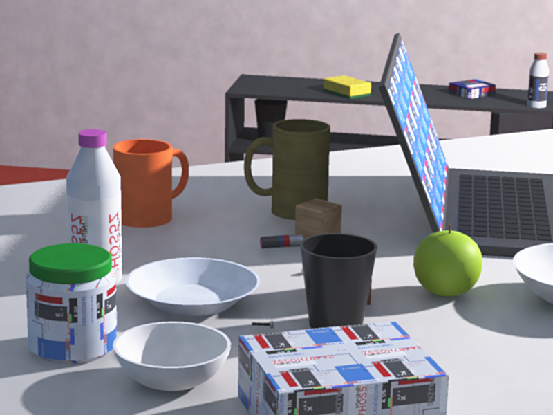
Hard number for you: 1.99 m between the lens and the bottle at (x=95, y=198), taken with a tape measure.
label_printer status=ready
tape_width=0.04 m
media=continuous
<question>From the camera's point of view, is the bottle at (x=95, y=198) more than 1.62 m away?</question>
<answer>yes</answer>
